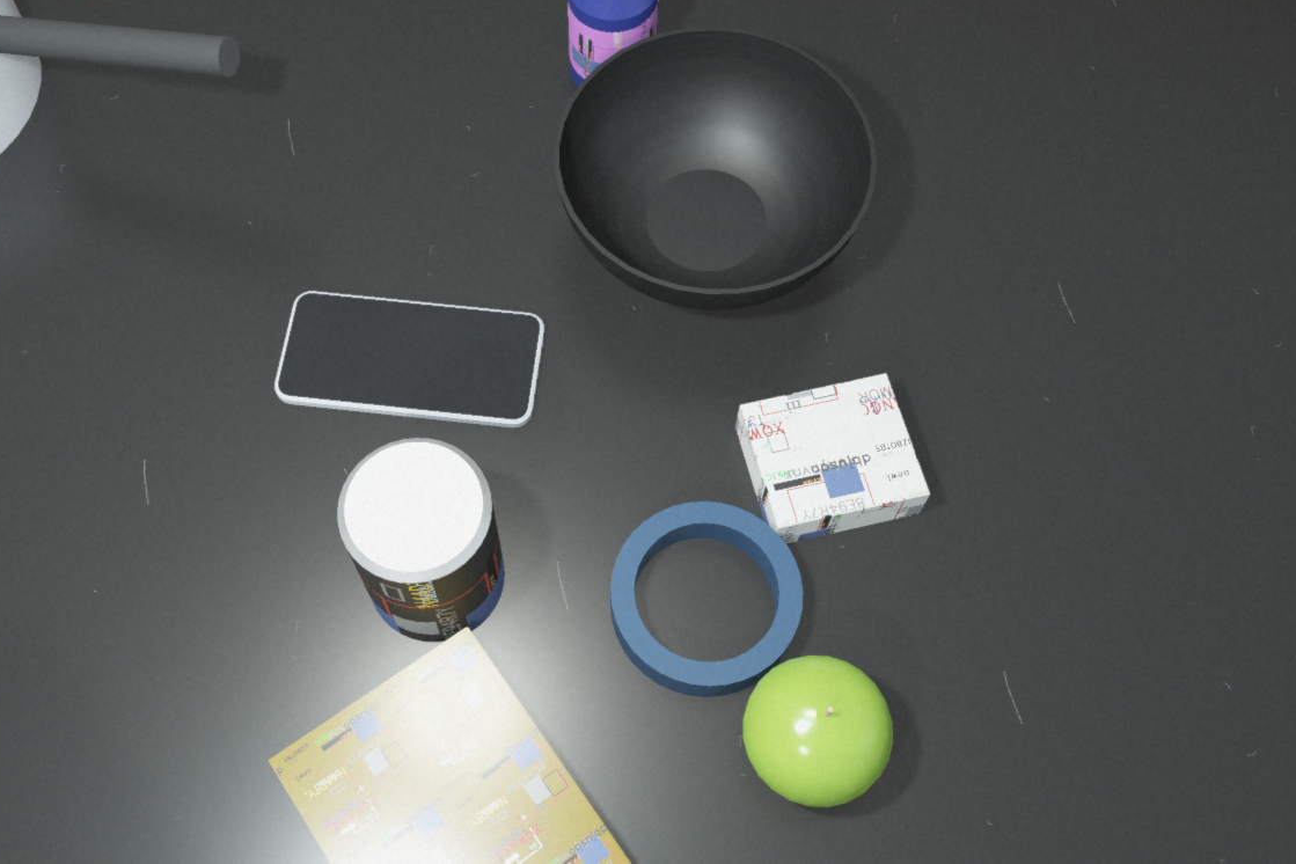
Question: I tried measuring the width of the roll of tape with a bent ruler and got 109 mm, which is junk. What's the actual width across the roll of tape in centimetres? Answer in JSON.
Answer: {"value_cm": 10}

